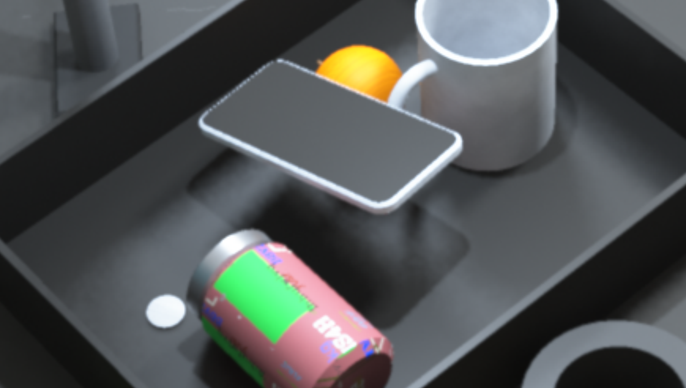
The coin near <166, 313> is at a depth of 145 centimeters.
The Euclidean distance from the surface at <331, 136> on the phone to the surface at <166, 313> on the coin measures 15 centimeters.
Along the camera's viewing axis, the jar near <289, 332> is 136 centimeters out.
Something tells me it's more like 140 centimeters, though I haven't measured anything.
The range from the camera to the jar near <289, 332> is 136 centimeters.
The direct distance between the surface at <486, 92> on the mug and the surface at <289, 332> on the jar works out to 20 centimeters.
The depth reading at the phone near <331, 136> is 143 centimeters.
